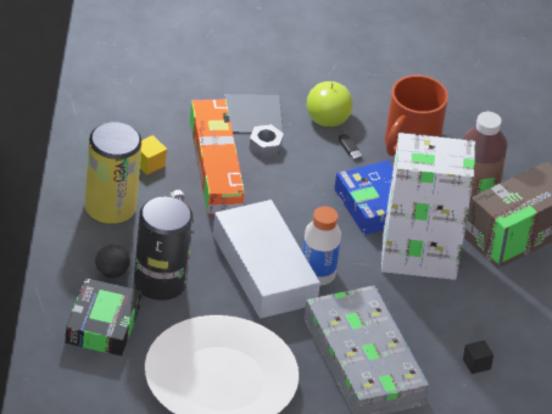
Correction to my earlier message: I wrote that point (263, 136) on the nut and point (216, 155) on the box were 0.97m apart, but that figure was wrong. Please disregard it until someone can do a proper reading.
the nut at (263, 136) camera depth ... 4.69m
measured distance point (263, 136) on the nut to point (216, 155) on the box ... 0.1m
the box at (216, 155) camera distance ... 4.62m
